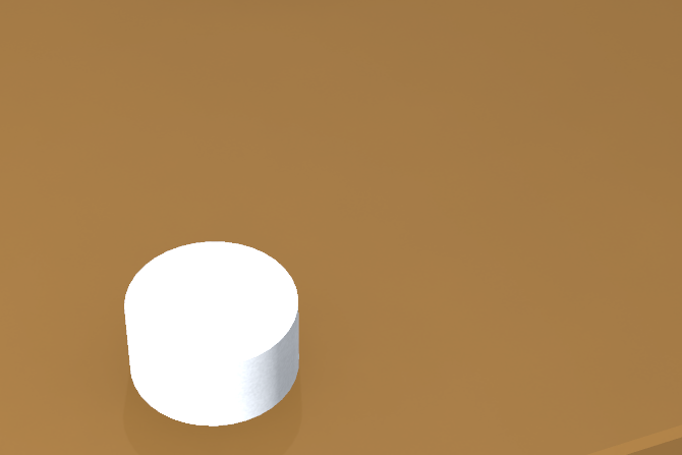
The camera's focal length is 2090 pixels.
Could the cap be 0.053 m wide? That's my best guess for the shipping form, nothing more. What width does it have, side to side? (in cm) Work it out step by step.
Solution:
Distance: about 49.4 cm
Opposite edges: (127, 335), (297, 331)
Size in the image = sqrt((297 - 127)^2 + (335 - 331)^2) = 170 px
Physical size = distance * size in the image / focal length = 49.4 * 170 / 2090 = 4.0 cm
